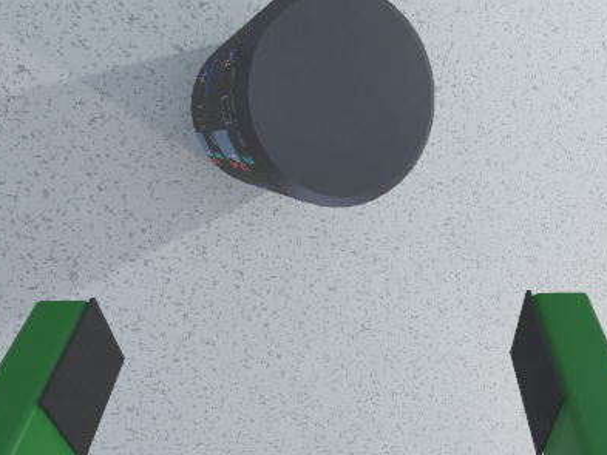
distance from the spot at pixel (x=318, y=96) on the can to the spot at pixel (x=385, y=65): 26 mm
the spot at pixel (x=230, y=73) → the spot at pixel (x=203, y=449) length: 216 mm
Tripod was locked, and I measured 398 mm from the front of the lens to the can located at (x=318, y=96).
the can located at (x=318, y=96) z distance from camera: 398 mm
